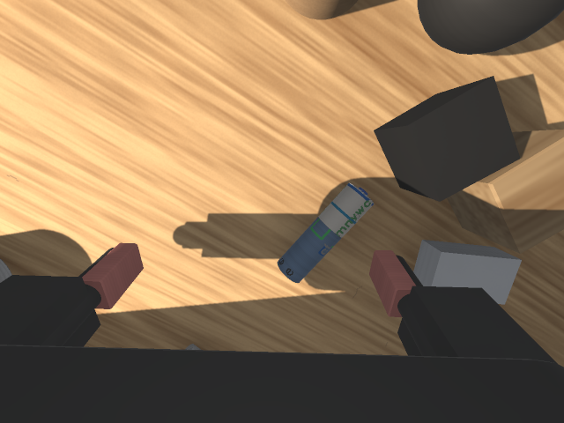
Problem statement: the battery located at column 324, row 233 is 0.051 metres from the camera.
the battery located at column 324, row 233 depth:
0.051 metres
